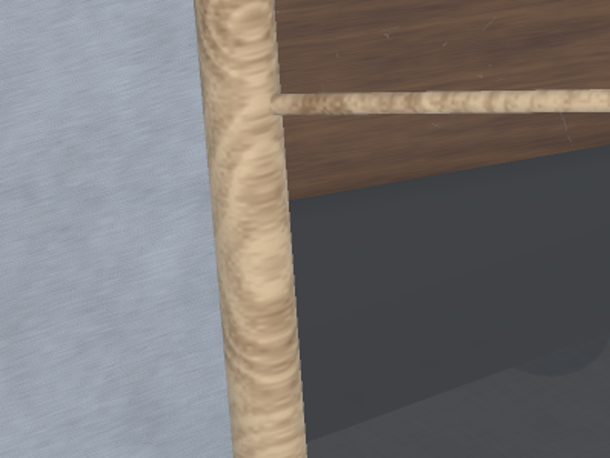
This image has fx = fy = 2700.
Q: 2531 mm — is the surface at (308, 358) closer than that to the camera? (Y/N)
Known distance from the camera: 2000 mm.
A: Y
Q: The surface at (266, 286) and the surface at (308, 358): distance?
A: 1468 mm
